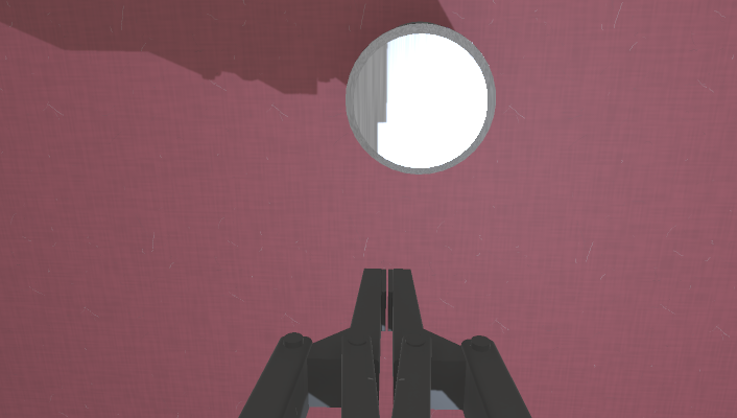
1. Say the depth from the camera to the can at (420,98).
About 24.1 cm from the camera.
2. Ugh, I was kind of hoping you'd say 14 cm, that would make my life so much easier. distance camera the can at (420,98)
Looks like 24.1 cm.
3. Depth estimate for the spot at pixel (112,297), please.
The spot at pixel (112,297) sits about 42.8 cm away.
